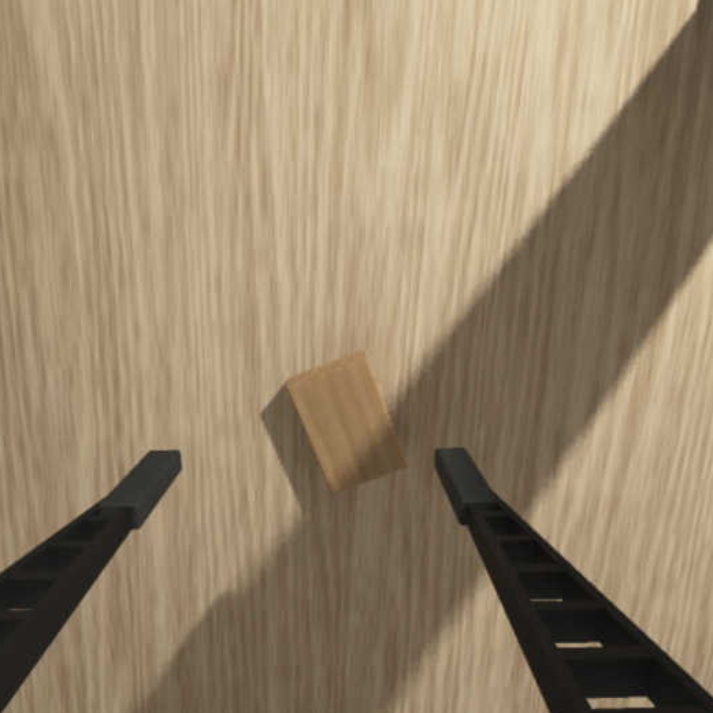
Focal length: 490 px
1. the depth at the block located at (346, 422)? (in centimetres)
26.8 cm.
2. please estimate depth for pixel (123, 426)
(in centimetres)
29 cm.
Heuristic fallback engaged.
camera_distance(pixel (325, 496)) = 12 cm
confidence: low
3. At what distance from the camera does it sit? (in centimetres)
30.3 cm.
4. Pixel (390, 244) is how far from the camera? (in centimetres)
27.2 cm.
